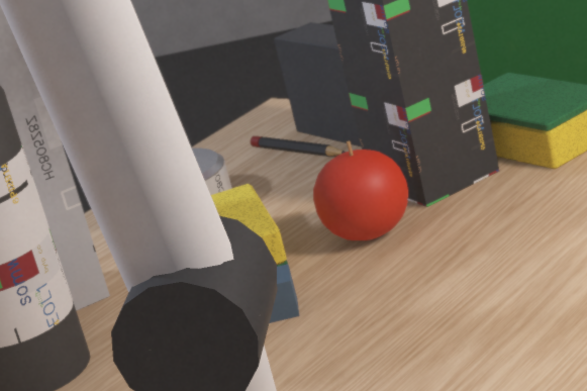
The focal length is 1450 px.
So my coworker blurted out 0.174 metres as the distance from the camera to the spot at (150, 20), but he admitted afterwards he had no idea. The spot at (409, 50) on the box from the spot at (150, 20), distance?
3.275 metres.

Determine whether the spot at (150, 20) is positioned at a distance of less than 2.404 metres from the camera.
Nope.

